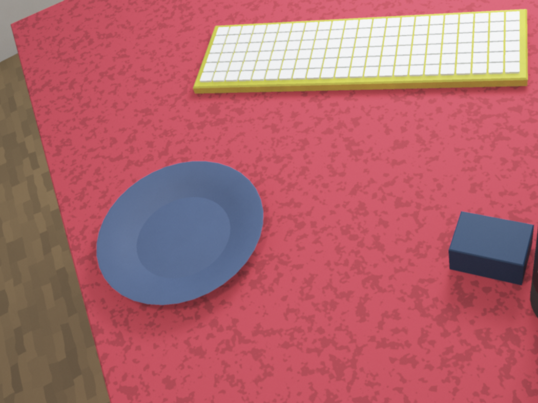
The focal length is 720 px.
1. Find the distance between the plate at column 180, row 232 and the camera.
~85.6 cm
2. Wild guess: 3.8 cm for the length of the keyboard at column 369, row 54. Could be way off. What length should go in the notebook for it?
~43 cm
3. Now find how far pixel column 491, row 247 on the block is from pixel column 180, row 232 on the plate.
~35.4 cm
